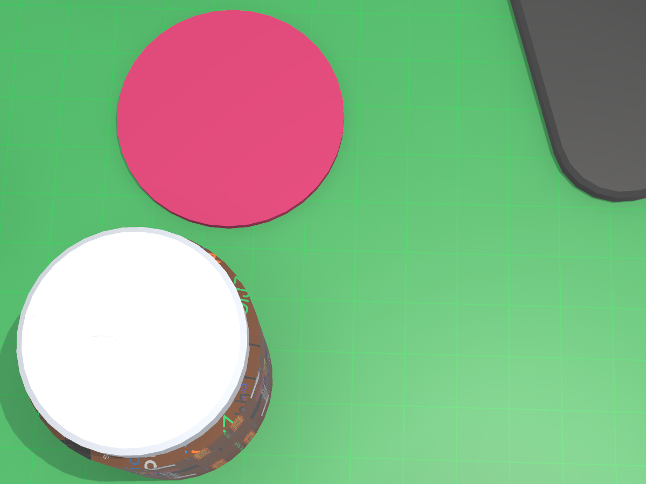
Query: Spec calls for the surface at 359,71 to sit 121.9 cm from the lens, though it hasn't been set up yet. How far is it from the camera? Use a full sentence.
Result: The depth at the surface at 359,71 is 50.8 cm.
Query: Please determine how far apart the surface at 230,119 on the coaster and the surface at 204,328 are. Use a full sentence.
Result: The Euclidean distance from the surface at 230,119 on the coaster to the surface at 204,328 measures 14.6 cm.
